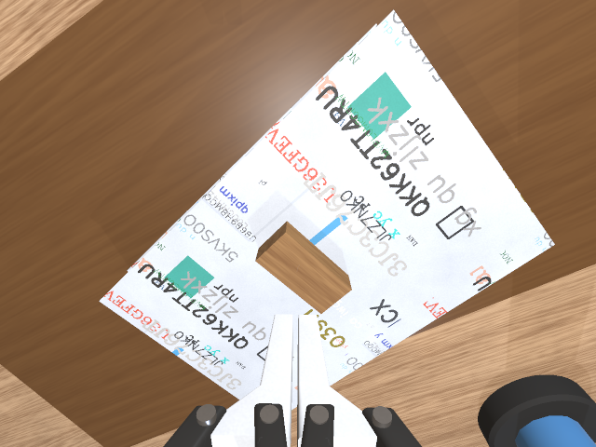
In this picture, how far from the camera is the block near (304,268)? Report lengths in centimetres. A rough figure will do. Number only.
17

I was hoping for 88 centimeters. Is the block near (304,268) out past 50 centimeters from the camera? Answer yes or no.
No

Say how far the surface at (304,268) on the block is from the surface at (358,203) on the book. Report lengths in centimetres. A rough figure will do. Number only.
4

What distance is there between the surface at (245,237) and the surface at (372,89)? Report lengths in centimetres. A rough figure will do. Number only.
10

